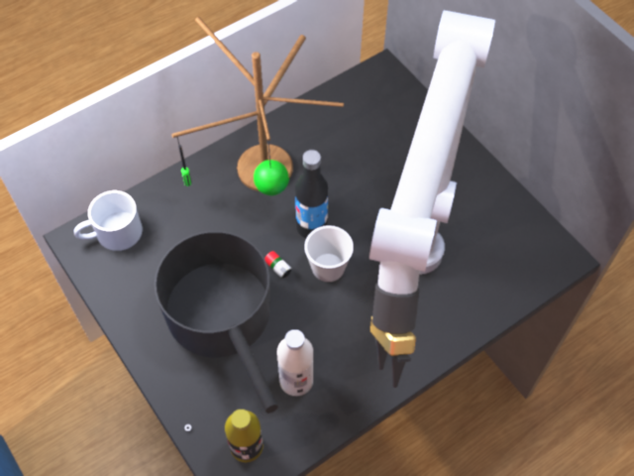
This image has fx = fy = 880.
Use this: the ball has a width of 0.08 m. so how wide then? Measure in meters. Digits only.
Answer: 0.08
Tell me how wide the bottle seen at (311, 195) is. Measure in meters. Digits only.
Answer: 0.07
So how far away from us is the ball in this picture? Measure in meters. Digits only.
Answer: 2.01
